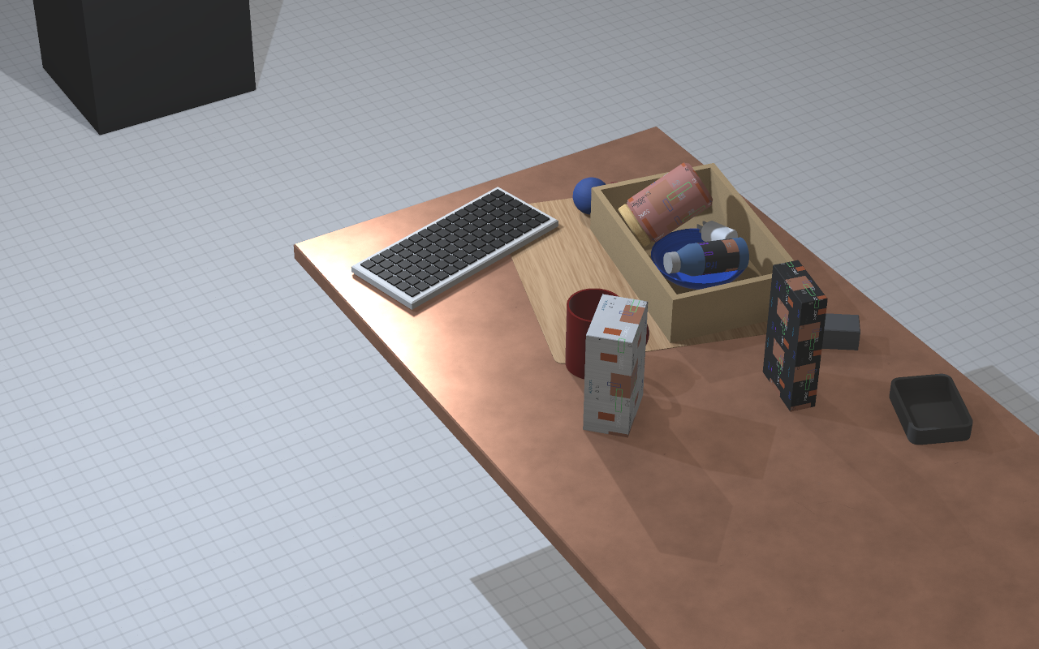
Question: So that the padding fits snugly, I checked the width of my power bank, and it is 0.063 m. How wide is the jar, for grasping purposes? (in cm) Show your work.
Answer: Depth ~ 309.3 cm
Edges: (651, 183), (679, 225)
Size in the image = sqrt((679 - 651)**2 + (225 - 183)**2) = 50 px
Focal length ~ 2130 px
Real size = depth * size in the image / focal length = 309.3 * 50 / 2130 = 7.3 cm
